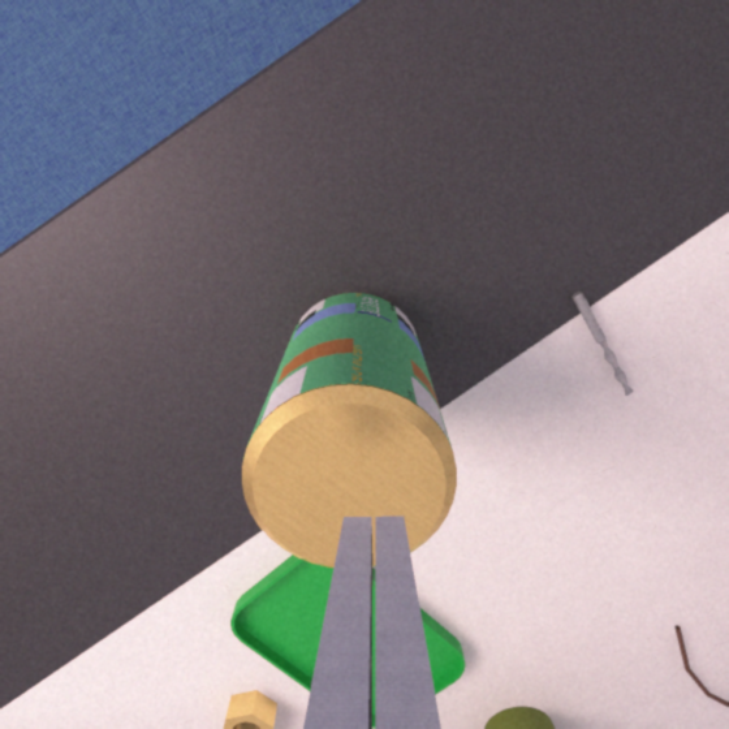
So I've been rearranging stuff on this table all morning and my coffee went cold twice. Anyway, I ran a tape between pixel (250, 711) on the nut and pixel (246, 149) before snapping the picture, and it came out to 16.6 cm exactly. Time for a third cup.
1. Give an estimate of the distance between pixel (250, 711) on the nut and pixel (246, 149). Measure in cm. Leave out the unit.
16.6
